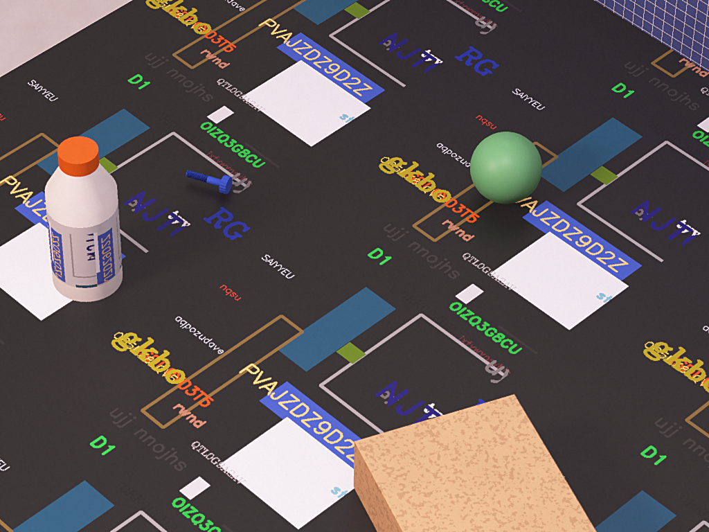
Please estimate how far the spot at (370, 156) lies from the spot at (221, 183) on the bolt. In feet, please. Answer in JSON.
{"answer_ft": 0.4}
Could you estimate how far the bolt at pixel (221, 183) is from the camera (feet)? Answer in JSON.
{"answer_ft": 7.3}
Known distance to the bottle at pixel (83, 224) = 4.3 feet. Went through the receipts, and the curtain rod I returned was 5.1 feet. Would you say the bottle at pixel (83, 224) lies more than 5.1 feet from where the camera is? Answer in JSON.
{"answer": false}
